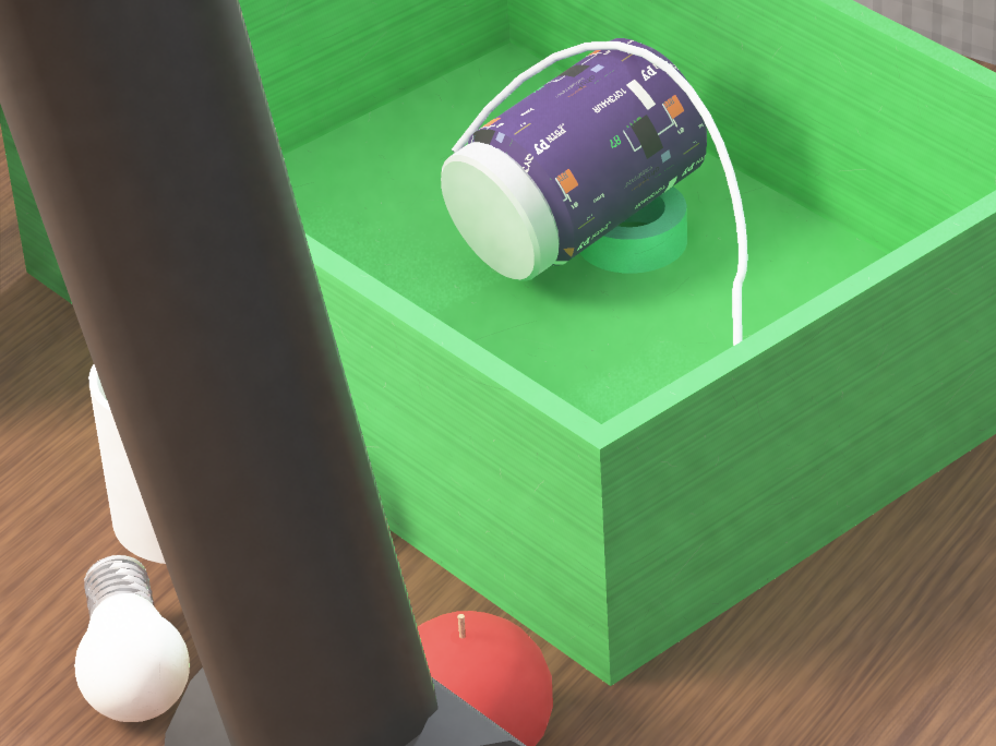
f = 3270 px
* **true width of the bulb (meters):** 0.04
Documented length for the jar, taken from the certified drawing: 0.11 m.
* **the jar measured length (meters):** 0.11
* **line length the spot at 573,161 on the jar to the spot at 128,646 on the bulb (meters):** 0.3
